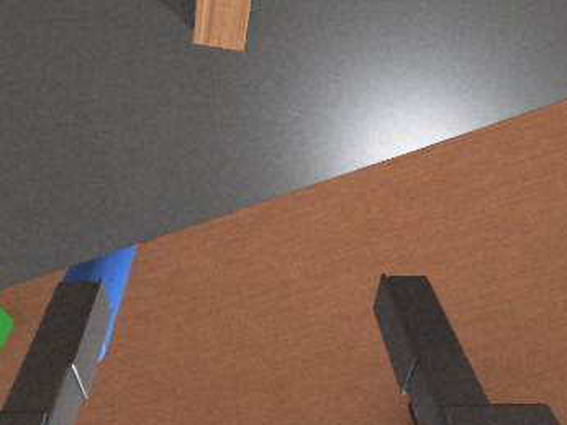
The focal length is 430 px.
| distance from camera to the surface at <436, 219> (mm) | 1565 |
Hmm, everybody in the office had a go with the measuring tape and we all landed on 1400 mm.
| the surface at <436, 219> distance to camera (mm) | 1400 |
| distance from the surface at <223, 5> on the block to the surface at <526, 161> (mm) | 1260 |
